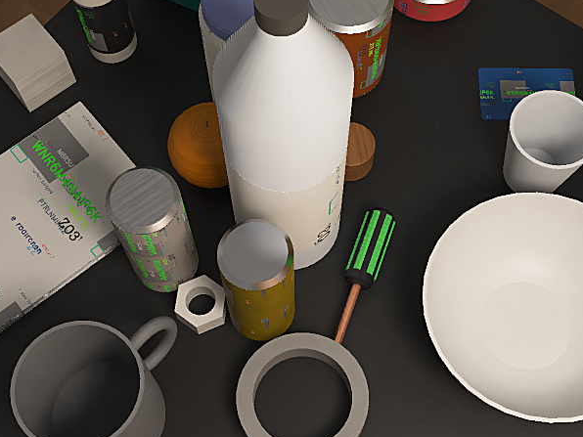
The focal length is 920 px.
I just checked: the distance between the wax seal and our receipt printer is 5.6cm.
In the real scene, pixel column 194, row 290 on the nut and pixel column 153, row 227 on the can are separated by 12cm, point to point.
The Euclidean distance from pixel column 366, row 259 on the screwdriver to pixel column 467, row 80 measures 20.9cm.
